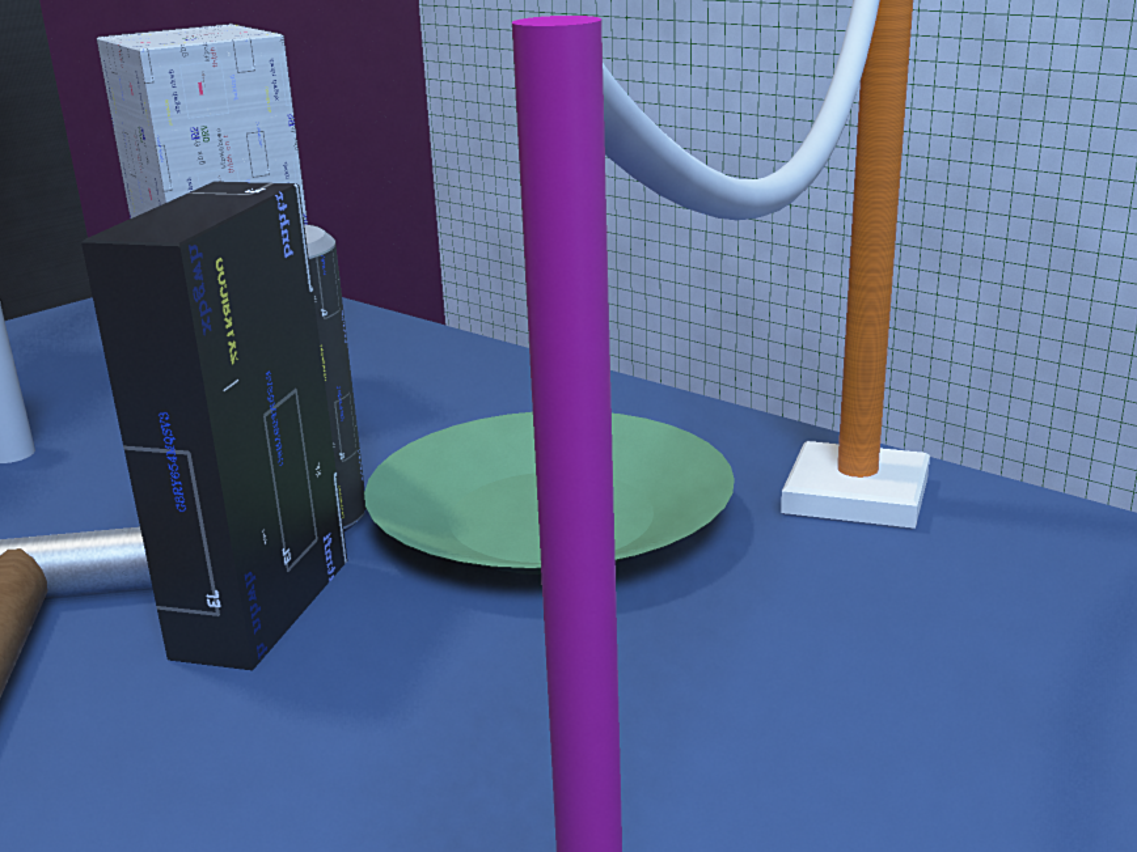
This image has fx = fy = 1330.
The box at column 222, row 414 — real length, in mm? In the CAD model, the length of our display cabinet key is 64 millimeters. 178 millimetres.
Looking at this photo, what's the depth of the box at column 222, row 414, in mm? 466 millimetres.
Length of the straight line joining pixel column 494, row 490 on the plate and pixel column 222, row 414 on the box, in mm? 189 millimetres.
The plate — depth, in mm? 634 millimetres.
